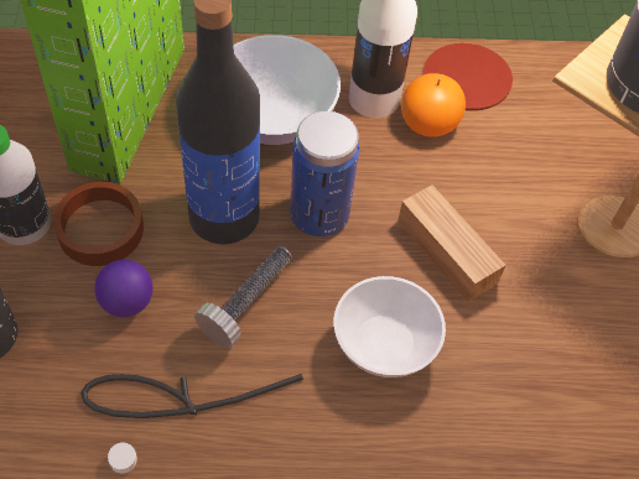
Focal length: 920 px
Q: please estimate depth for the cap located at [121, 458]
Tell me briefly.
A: 81.7 cm or so.
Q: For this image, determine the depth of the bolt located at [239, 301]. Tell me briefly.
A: Looks like 88.9 cm.
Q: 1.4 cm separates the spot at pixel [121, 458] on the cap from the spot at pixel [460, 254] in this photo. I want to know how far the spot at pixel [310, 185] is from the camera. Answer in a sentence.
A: The depth is 89.6 cm.
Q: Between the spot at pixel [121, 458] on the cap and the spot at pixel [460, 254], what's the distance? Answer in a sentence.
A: I think there's been a mix-up: it looks like 38.1 cm, not 1.4 cm.
